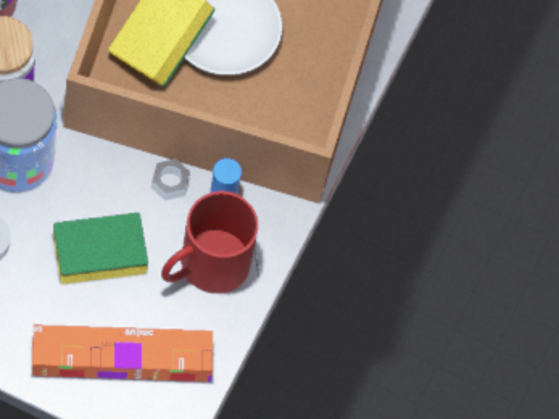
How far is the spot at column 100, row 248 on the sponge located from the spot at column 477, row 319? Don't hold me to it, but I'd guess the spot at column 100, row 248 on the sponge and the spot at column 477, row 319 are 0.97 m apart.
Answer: Approx. 0.85 m
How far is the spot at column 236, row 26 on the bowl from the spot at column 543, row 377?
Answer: Approx. 0.79 m
